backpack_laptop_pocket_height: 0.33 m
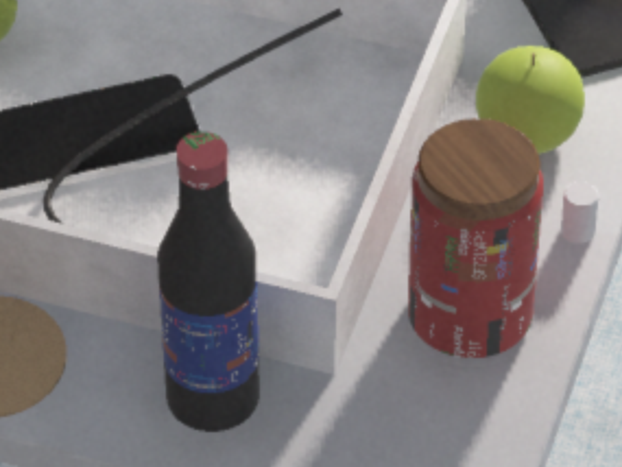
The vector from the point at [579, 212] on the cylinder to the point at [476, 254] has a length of 0.15 m.
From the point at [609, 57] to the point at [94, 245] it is 0.42 m.
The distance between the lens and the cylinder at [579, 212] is 2 m.
